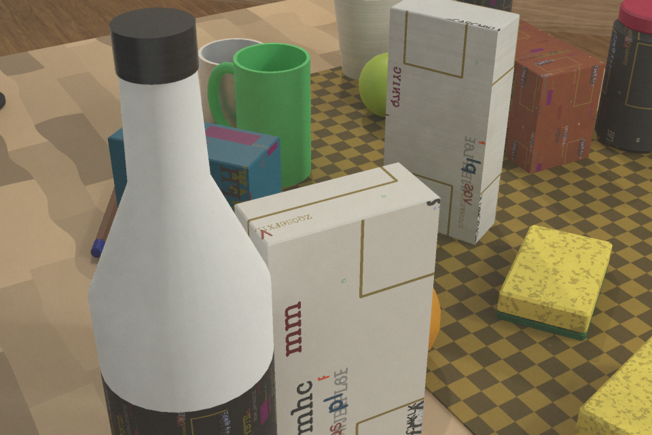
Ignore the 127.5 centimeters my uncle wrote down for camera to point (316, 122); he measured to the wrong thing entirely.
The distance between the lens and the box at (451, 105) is 68.1 centimeters.
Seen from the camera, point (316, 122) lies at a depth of 91.4 centimeters.
